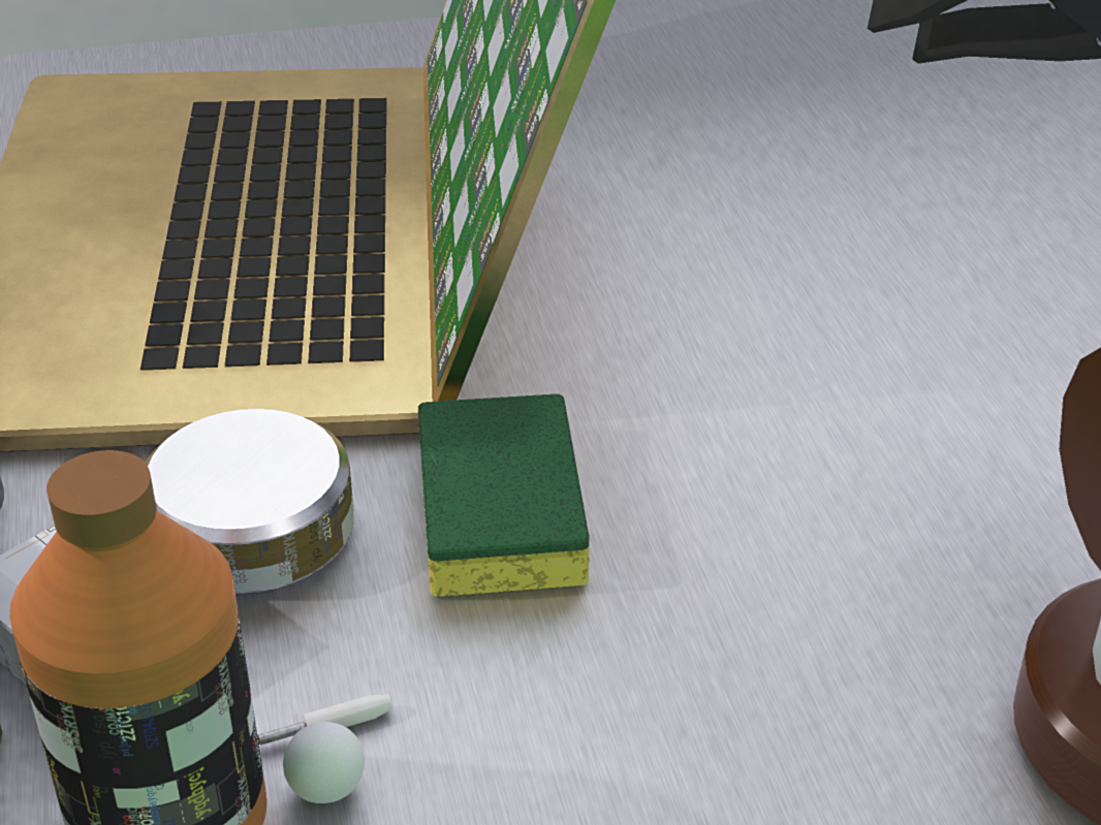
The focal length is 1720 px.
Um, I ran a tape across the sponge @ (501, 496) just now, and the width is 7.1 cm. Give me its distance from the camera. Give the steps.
Actual size ≈ 7.1 cm (as stated)
Endpoints: (423, 499), (579, 489)
Size in pixels = √((579 − 423)² + (499 − 489)²) = 156 px
Depth = focal length × actual size ÷ size in pixels = 1720 × 7.1 ÷ 156 = 78.3 cm
